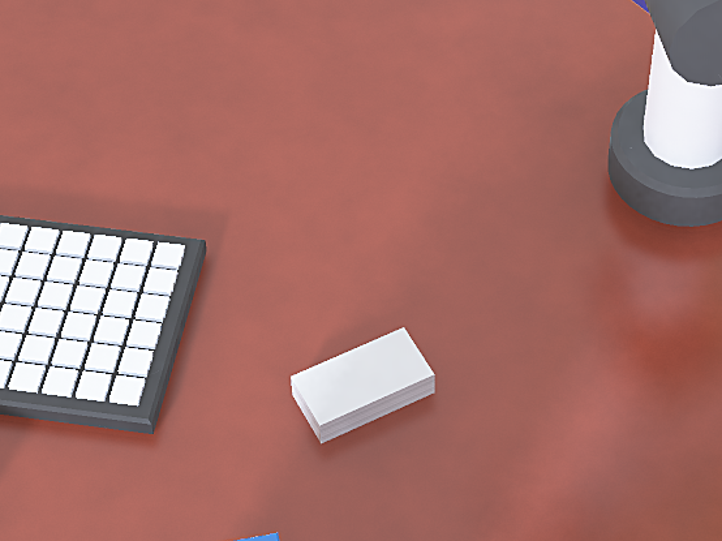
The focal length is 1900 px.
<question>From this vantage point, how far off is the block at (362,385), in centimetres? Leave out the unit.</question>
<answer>105</answer>
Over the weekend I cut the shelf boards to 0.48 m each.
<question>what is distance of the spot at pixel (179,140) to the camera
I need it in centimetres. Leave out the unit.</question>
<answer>118.8</answer>
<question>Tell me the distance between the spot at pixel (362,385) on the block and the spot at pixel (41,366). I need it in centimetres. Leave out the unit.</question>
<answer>18</answer>
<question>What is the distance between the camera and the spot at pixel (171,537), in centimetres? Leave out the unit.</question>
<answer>101.7</answer>
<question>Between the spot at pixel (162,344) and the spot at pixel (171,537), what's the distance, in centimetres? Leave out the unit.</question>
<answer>11.7</answer>
